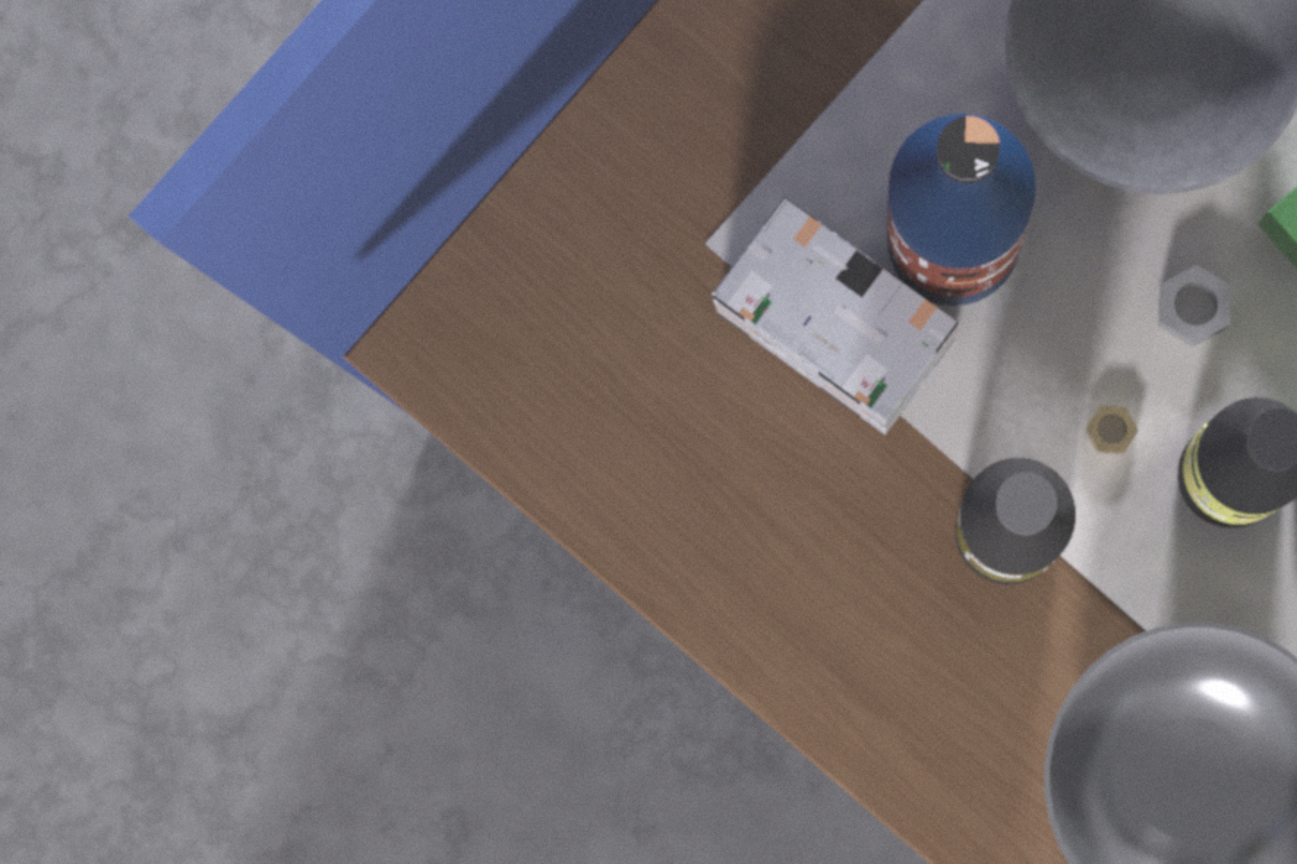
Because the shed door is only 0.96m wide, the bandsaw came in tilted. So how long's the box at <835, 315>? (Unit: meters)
0.12
